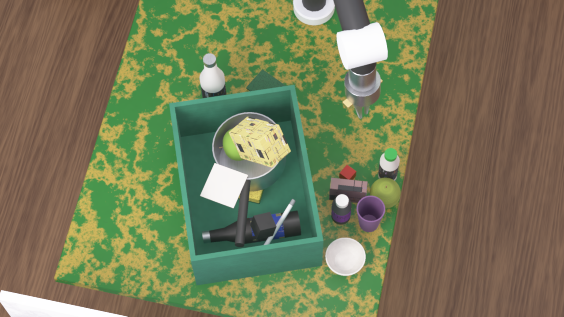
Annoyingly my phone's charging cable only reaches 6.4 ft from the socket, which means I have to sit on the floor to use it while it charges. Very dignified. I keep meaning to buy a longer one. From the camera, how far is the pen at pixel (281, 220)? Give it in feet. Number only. 9.6
